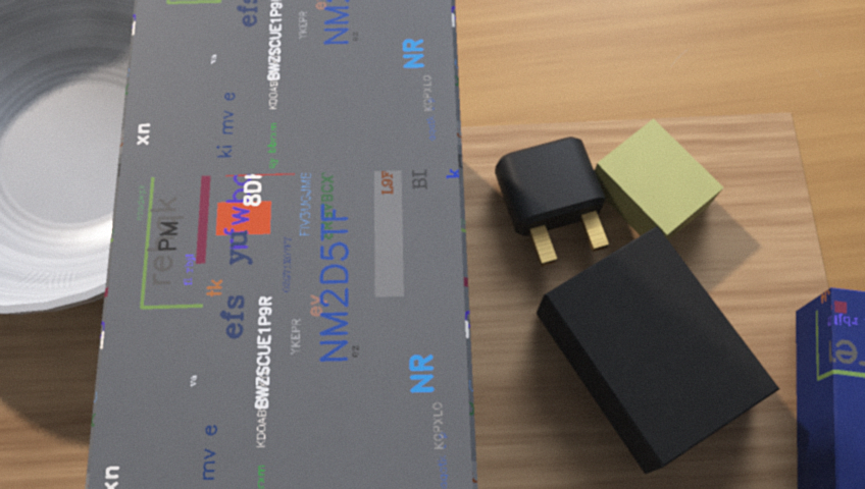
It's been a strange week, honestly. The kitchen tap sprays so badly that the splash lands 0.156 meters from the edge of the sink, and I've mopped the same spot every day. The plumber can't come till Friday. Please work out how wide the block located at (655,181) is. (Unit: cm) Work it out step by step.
Distance from the camera ≈ 34.9 cm
Edge pixels: (618, 145), (690, 220)
Size in pixels = √((690 − 618)² + (220 − 145)²) = 104 px
Focal length ≈ 870 px
Actual size = distance from the camera × size in pixels ÷ focal length = 34.9 × 104 ÷ 870 = 4.2 cm
